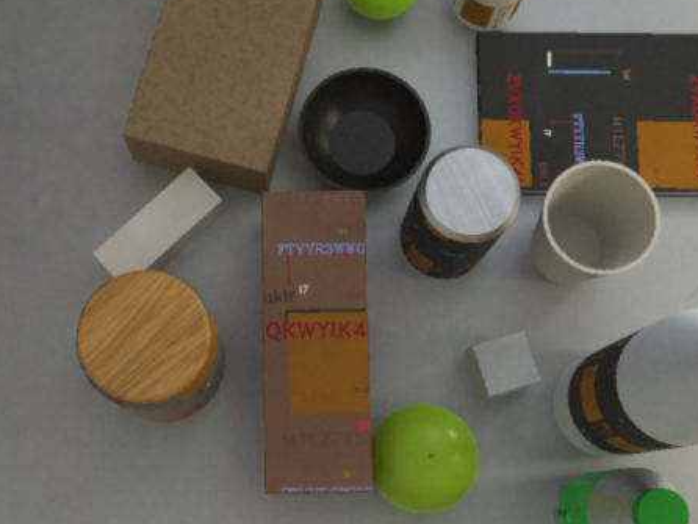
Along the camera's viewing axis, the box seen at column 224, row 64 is 77.7 cm out.
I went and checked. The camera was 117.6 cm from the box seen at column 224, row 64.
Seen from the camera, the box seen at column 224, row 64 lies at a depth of 117.6 cm.
